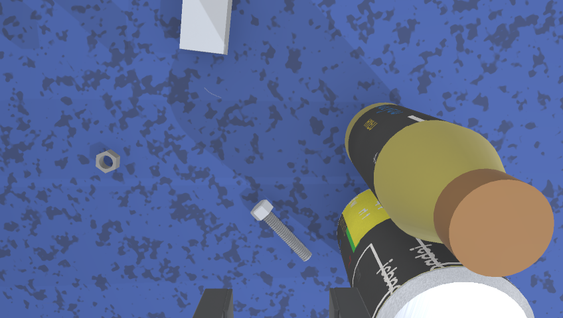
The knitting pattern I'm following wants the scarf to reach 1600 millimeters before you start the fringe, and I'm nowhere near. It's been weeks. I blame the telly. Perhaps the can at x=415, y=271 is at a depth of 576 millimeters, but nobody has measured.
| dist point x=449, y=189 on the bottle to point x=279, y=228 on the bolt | 158 millimeters |
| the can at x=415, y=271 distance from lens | 163 millimeters |
